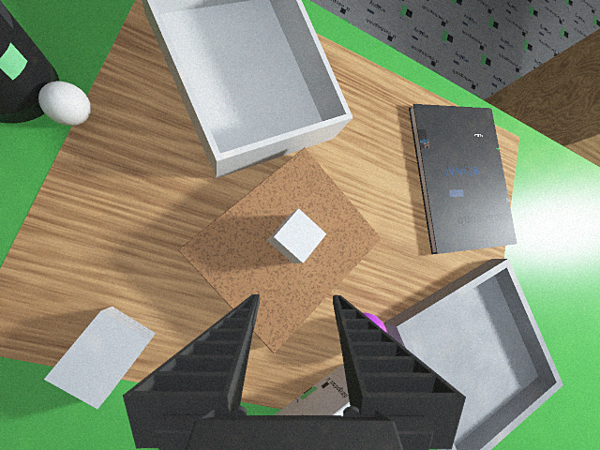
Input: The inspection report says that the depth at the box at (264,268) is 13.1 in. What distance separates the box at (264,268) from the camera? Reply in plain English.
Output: It's 13.1 in, as stated.
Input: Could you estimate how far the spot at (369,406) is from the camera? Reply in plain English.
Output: The camera is 4.9 in from the spot at (369,406).
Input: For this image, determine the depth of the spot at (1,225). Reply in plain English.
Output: The depth is 11.8 in.
